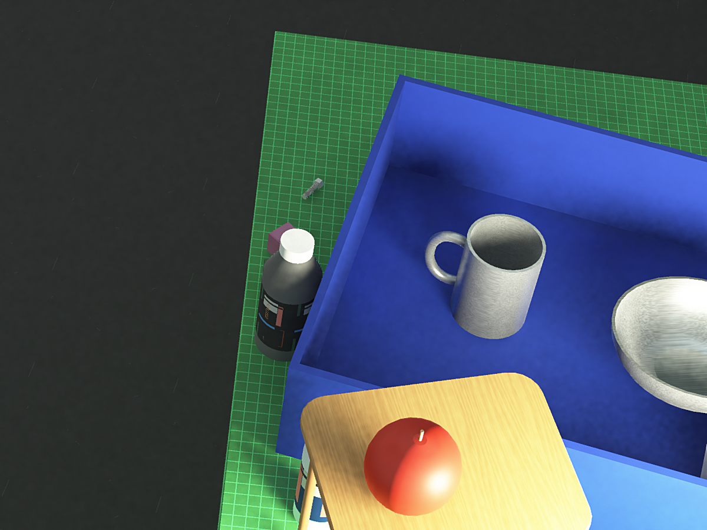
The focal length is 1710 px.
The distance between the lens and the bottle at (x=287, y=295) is 153cm.
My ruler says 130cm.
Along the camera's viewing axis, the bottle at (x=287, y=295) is 130cm out.
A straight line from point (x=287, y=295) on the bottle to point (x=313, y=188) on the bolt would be 21cm long.
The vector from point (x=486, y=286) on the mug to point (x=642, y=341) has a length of 13cm.
